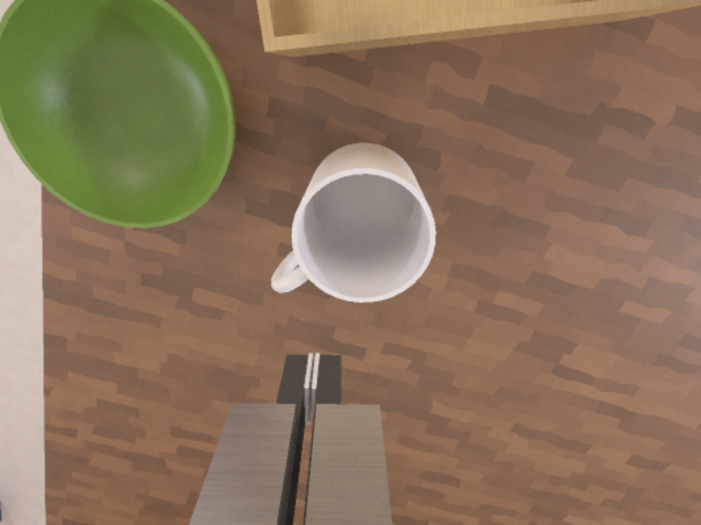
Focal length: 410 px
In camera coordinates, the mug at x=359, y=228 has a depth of 0.31 m.
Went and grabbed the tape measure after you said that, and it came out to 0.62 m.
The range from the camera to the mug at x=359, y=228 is 0.62 m.
